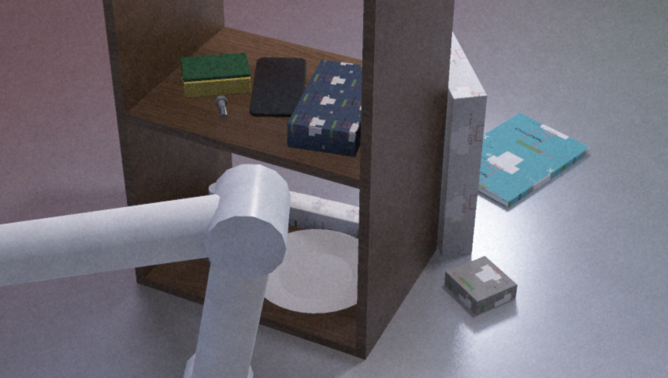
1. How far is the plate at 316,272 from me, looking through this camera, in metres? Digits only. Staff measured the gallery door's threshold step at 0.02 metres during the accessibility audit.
1.87
